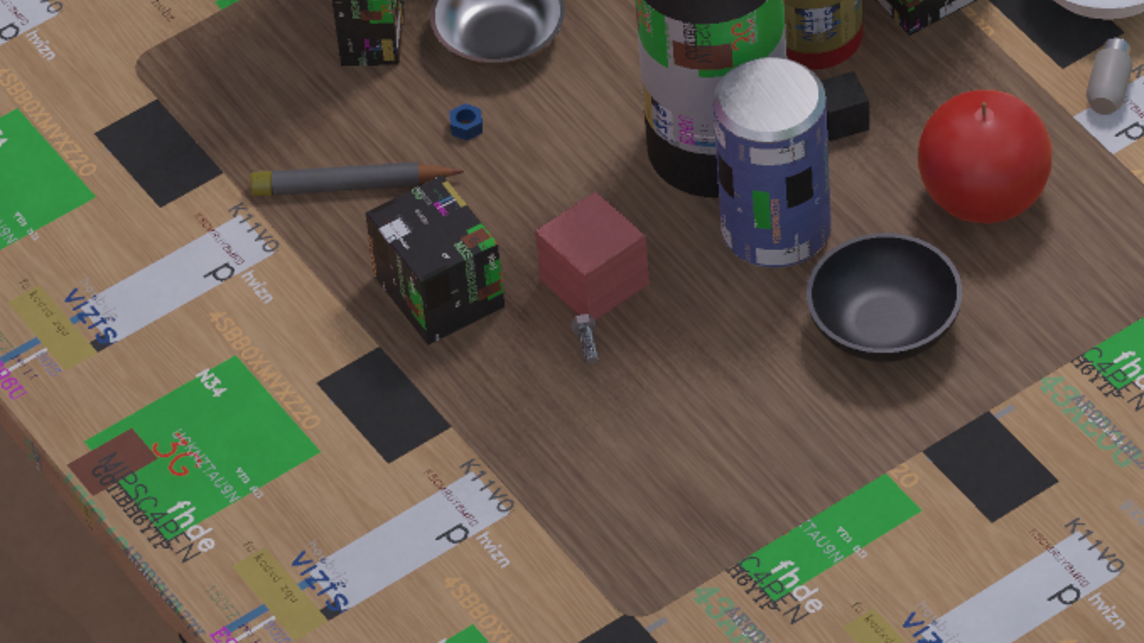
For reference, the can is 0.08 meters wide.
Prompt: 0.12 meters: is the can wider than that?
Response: No

